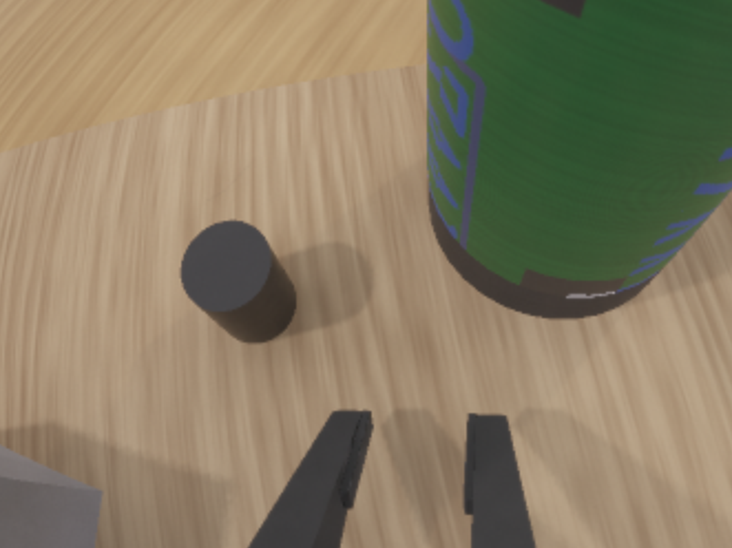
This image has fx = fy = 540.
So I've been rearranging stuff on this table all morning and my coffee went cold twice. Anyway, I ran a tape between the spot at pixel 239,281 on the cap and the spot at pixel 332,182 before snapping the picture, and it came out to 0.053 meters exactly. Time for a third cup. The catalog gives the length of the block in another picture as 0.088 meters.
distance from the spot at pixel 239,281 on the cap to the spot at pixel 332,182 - 0.053 meters.
